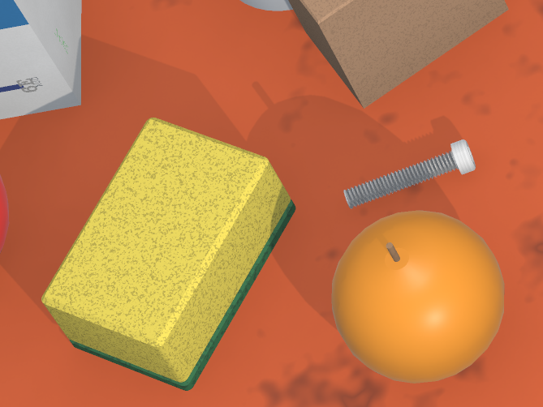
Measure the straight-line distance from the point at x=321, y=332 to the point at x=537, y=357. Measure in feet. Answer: The distance from the point at x=321, y=332 to the point at x=537, y=357 is 0.3 ft.
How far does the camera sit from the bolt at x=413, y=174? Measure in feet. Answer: In camera coordinates, the bolt at x=413, y=174 has a depth of 5.5 ft.
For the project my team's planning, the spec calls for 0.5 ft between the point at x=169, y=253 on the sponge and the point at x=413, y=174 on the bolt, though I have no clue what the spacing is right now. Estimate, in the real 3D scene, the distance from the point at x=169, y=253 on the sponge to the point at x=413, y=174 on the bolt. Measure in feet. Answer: Going straight from the point at x=169, y=253 on the sponge to the point at x=413, y=174 on the bolt covers 0.3 ft.
